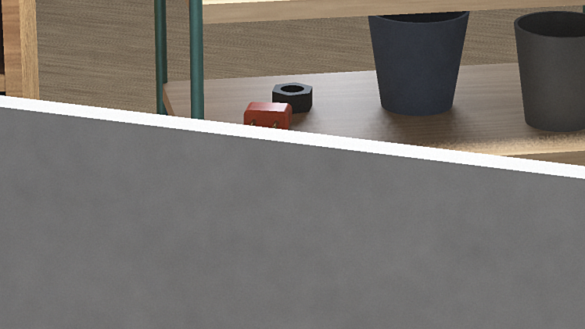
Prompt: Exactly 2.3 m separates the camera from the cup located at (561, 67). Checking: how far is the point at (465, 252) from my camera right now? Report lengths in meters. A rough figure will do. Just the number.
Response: 1.7

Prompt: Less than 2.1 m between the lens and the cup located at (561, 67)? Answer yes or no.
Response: No.

